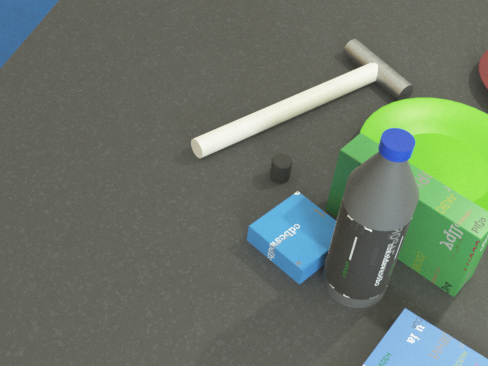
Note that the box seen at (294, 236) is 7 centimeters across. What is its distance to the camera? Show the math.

True size = 7.0 cm, as given
Opposite edges: (269, 211), (326, 259)
Size in the image = √((326 - 269)² + (259 - 211)²) = 75 px
Focal length ≈ 830 px
Distance = focal length · true size / size in the image = 830 · 7.0 / 75 = 77.5 cm
